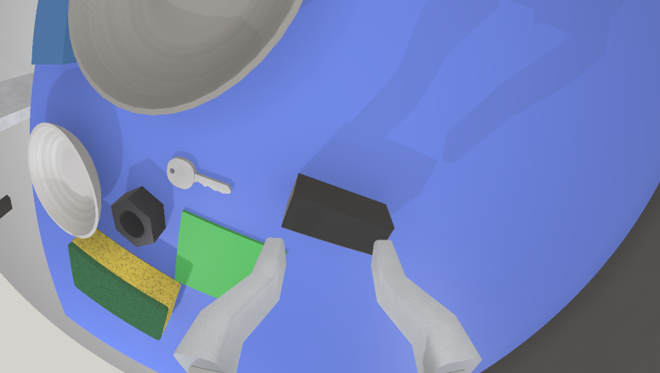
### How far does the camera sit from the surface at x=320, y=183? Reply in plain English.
Approximately 16.3 centimeters.

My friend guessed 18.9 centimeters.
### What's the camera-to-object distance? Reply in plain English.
Estimated at 16.3 centimeters.

